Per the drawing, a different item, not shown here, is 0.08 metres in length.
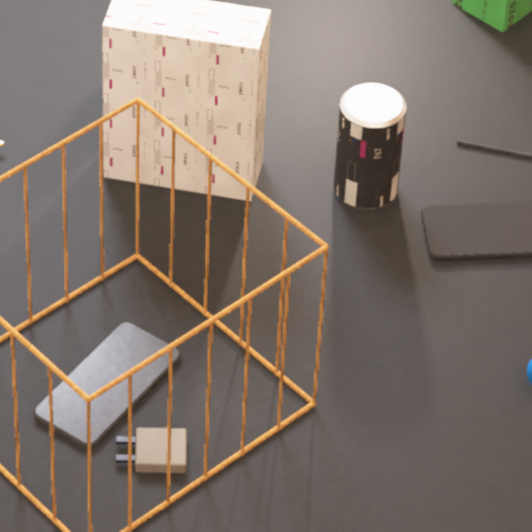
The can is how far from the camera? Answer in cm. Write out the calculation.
True span ≈ 13.2 cm
Edge pixels: (364, 208), (375, 83)
Apparent span = √((375 − 364)² + (208 − 83)²) = 125 px
Focal length ≈ 2440 px
Distance = focal length × true span / apparent span = 2440 × 13.2 / 125 = 257.7 cm
